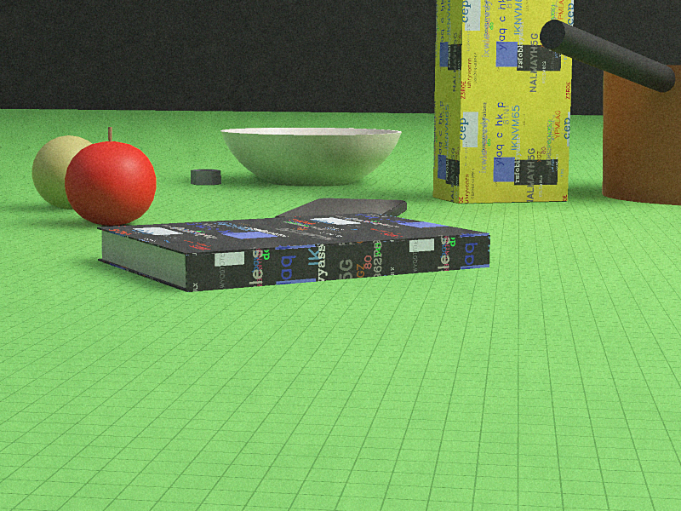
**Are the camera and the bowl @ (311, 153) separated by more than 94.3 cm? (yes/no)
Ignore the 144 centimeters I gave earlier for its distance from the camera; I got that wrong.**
Yes

